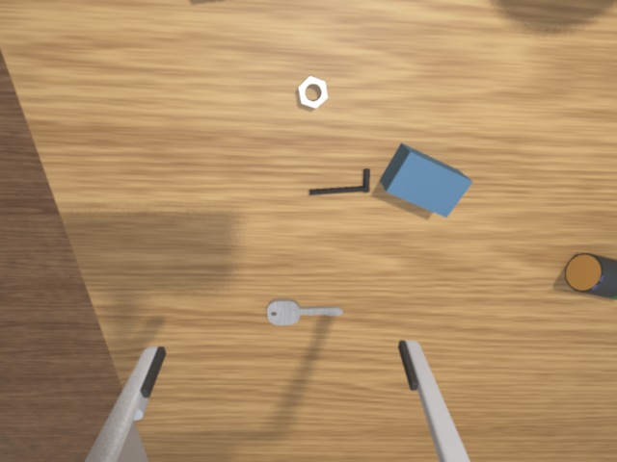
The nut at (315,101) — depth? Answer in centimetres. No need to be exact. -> 17
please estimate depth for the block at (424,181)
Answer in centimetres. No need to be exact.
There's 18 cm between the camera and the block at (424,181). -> 18
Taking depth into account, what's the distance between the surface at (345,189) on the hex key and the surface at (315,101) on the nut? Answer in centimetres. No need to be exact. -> 5
